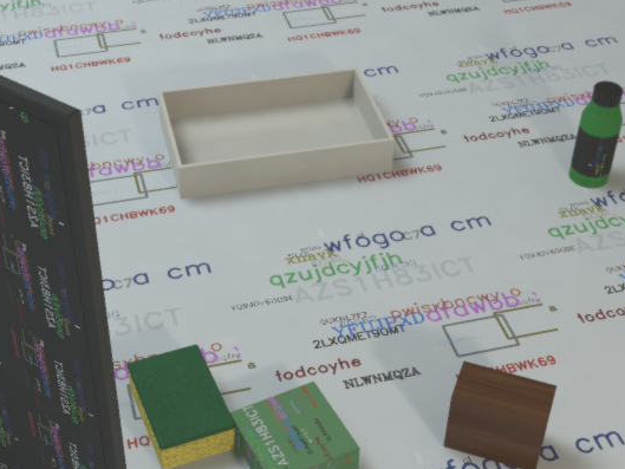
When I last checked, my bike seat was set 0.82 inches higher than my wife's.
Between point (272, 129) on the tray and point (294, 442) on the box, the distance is 18.6 inches.
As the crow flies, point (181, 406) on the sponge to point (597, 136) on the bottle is 21 inches.
